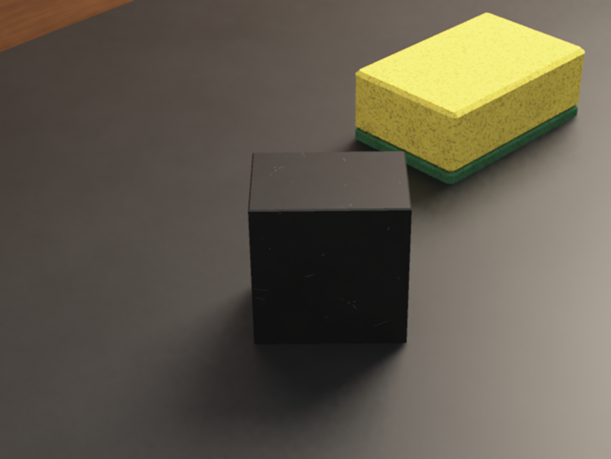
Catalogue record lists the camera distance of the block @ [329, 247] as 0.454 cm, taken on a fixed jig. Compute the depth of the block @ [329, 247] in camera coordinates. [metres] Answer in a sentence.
It looks closer to 0.454 m, so I'd double-check that 0.454 cm.
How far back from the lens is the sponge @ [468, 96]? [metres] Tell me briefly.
Maybe 0.567 m.
